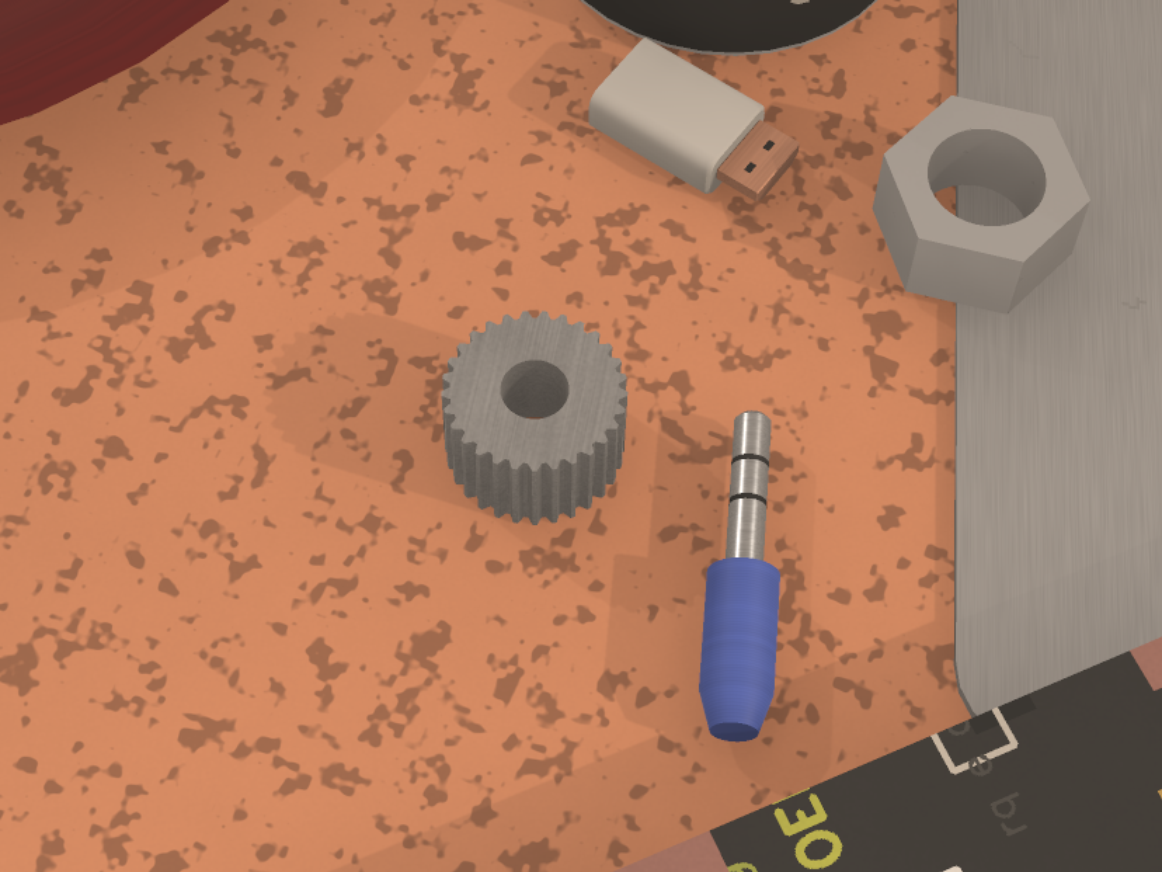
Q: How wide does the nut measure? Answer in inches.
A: around 1.4 in
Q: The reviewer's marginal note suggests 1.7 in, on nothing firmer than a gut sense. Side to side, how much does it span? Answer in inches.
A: around 1.4 in
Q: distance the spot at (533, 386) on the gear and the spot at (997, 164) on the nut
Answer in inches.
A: around 3.8 in
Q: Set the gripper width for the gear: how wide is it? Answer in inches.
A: around 1.2 in
